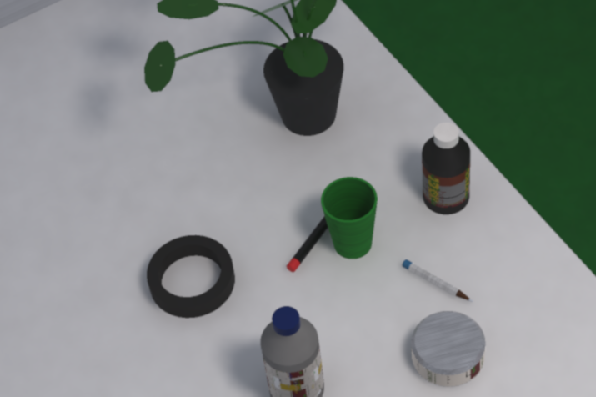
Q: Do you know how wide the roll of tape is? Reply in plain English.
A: 0.1 m or so.
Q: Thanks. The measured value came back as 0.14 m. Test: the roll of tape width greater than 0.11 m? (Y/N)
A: Y
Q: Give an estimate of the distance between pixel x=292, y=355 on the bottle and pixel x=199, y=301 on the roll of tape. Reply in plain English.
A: 0.27 m
